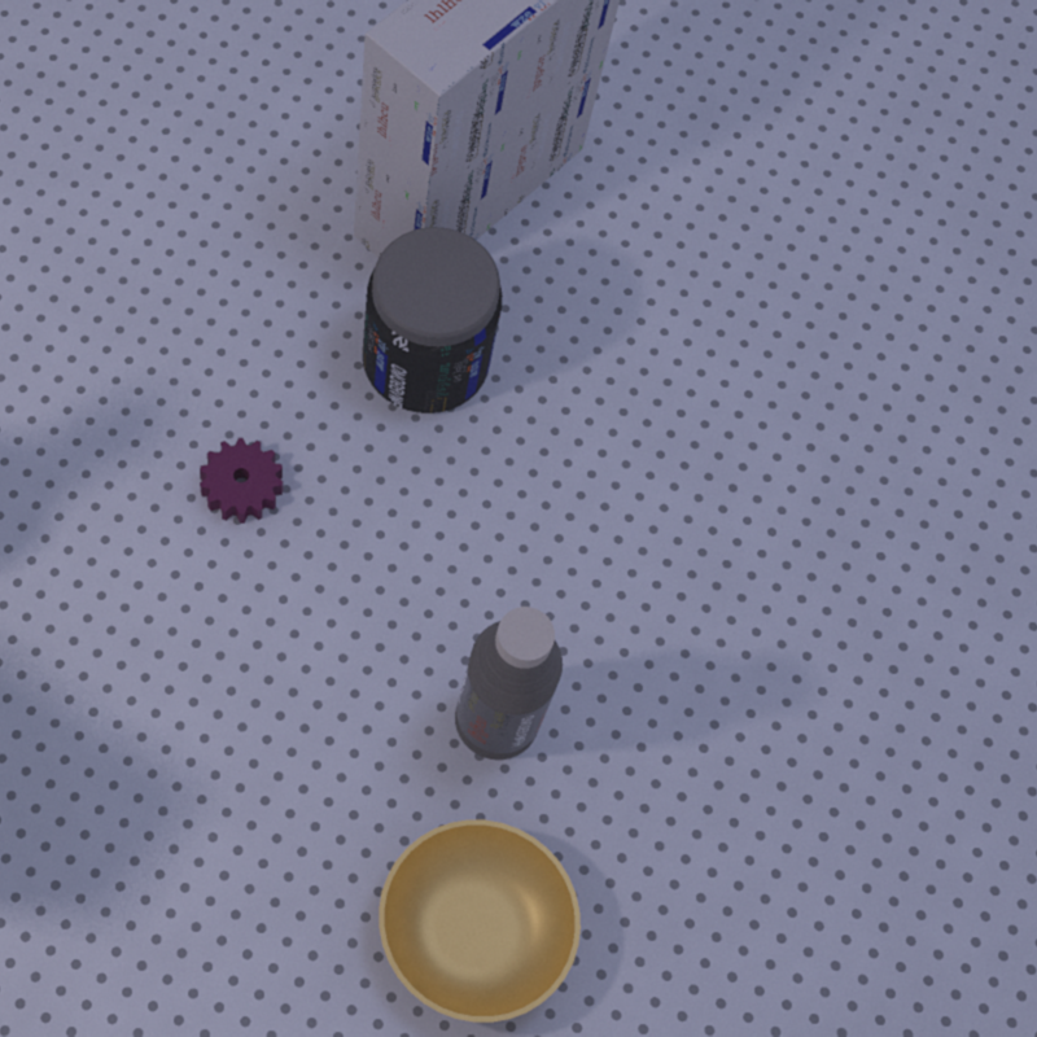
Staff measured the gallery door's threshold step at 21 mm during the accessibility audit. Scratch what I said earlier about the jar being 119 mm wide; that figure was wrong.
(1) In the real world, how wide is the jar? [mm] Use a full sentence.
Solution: The physical width of the jar comes out to 80 mm.
